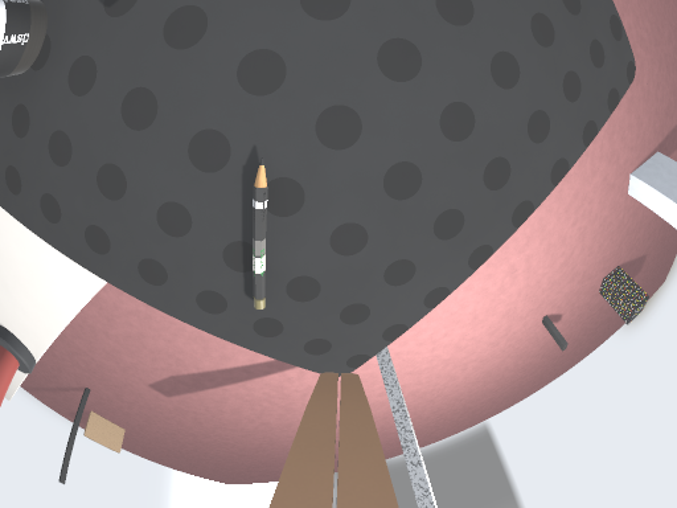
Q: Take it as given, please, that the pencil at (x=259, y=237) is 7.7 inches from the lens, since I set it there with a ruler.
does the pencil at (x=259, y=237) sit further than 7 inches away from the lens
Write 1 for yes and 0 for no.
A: 1
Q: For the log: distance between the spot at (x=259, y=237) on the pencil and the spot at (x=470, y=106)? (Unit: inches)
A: 7.1 inches
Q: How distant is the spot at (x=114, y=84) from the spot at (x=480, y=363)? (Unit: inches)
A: 118 inches
